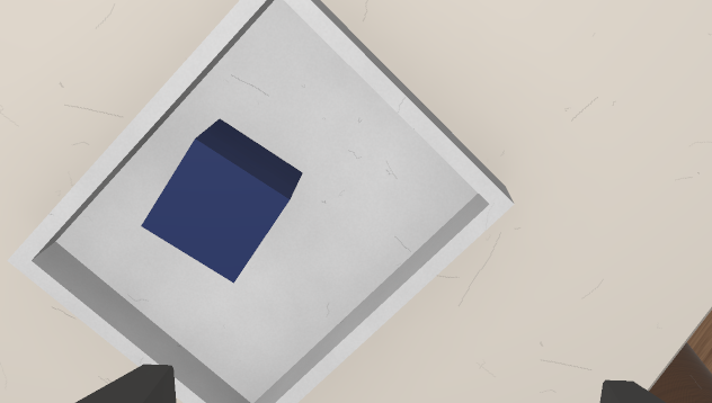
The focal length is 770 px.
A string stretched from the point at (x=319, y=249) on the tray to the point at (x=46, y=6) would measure 0.116 m.
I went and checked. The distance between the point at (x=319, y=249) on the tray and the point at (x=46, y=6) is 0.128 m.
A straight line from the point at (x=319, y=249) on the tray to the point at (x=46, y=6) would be 0.128 m long.
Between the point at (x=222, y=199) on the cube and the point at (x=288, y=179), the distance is 0.027 m.
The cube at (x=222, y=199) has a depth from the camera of 0.25 m.
